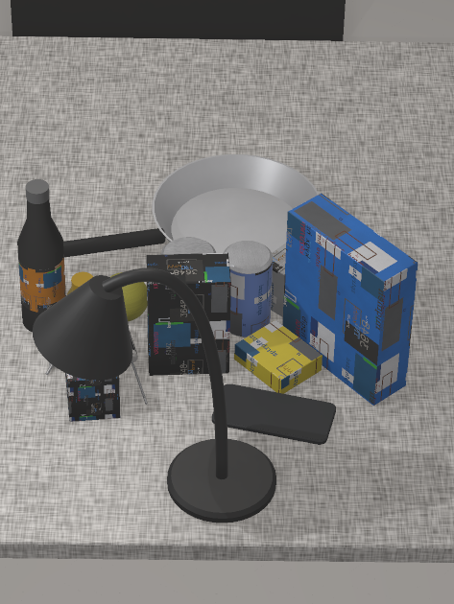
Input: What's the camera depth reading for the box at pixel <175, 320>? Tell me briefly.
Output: The box at pixel <175, 320> sits about 274 centimeters away.
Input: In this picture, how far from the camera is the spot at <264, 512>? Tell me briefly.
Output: Close to 263 centimeters.
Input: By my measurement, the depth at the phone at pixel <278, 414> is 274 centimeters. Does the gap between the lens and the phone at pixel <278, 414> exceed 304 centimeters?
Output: No
